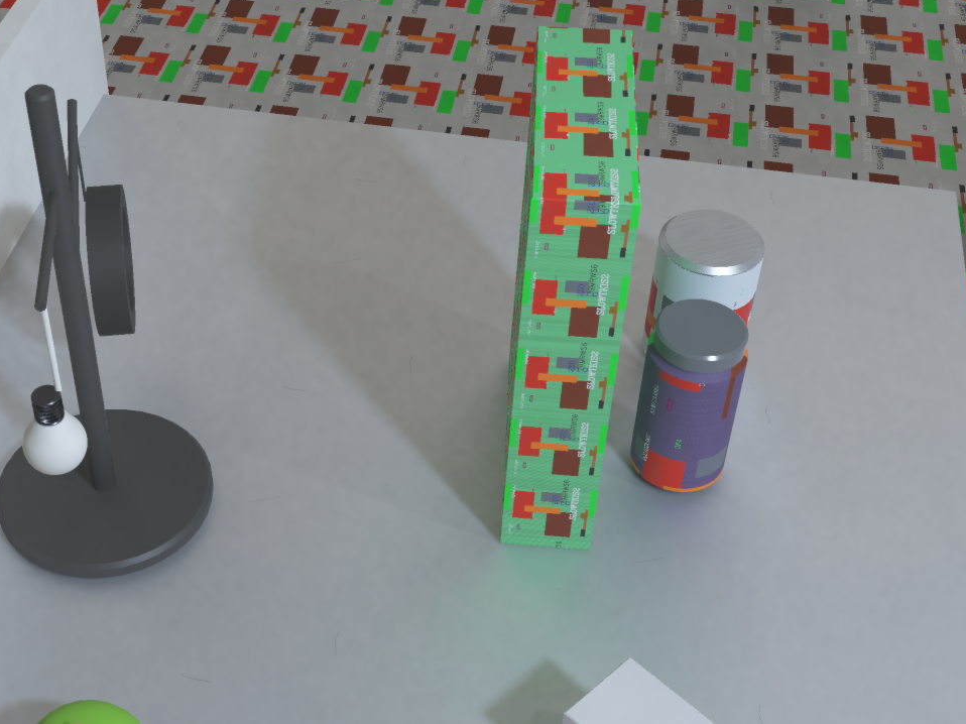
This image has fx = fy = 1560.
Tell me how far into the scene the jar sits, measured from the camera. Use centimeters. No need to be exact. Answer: 101 centimeters
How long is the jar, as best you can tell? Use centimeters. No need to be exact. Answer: 14 centimeters
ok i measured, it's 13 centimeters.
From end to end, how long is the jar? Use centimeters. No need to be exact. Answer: 13 centimeters
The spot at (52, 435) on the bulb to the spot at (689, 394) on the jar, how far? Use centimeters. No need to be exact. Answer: 40 centimeters
